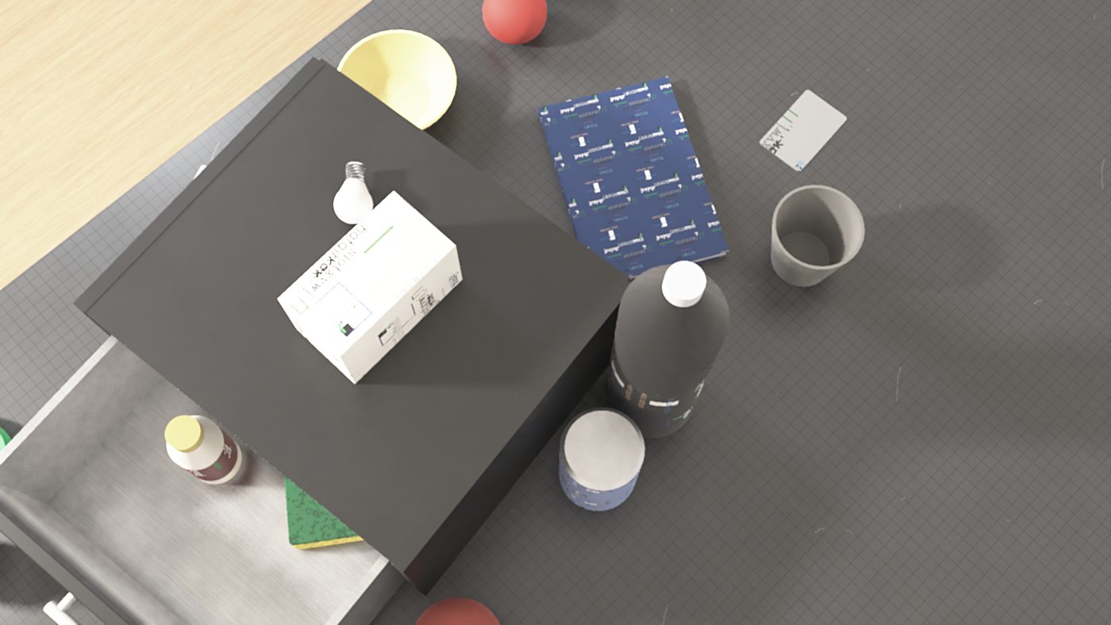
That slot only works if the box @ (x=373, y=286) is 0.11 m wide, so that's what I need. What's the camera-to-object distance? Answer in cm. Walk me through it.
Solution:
Real span ≈ 13.1 cm
Edges: (314, 343), (433, 226)
Span in pixels = √((433 − 314)² + (343 − 226)²) = 167 px
Focal length ≈ 1160 px
Depth = focal length × real span / span in pixels = 1160 × 13.1 / 167 = 91.0 cm
